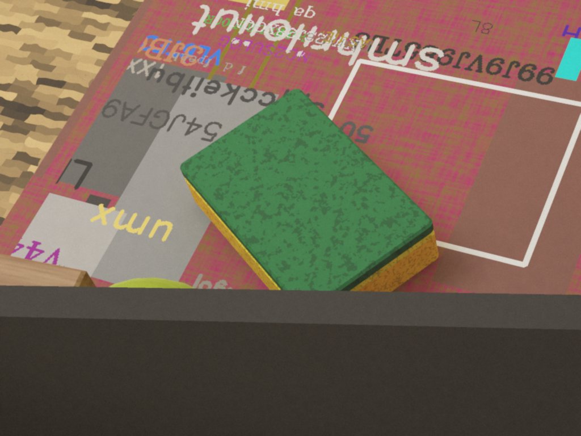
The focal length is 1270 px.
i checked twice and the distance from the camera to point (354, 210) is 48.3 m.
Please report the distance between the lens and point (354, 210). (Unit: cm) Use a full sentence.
Roughly 48.3 centimetres. The 48.3 m figure must have the wrong number or unit.

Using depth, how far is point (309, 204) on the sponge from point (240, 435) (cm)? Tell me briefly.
Looks like 22.1 centimetres.

